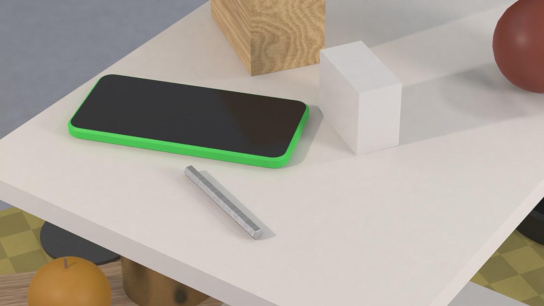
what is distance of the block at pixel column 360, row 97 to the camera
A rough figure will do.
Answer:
87 cm
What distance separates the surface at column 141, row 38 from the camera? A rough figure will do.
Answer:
297 cm
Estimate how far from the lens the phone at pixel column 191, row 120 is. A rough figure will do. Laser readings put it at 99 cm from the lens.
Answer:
99 cm
